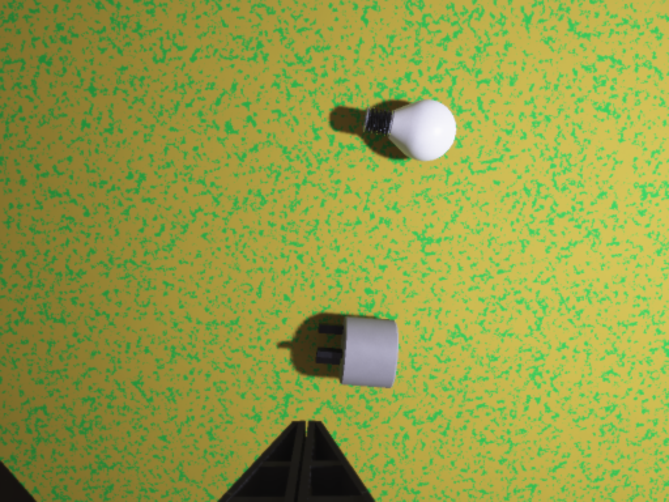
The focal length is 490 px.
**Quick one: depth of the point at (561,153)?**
Looks like 33.2 cm.

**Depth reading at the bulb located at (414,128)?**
It's roughly 29.3 cm from the lens.

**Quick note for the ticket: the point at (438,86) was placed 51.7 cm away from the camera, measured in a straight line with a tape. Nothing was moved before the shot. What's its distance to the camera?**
That's given as 51.7 cm.

